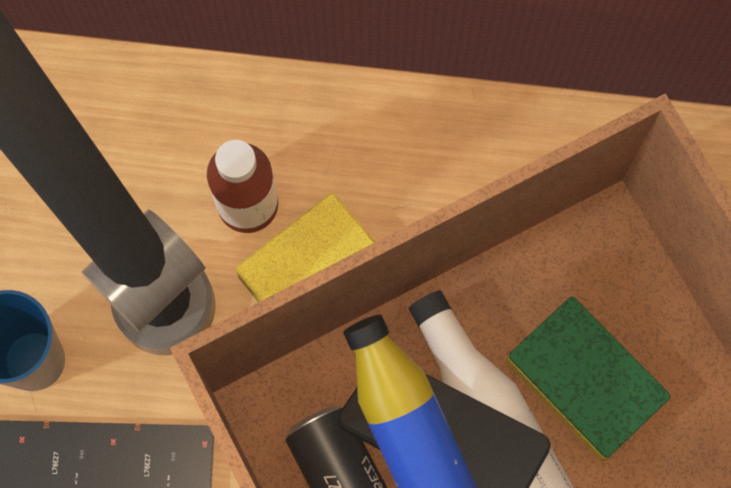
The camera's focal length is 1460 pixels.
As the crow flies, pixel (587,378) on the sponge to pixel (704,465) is 12 centimeters.
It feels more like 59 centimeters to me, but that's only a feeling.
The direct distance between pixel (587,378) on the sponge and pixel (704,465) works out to 12 centimeters.
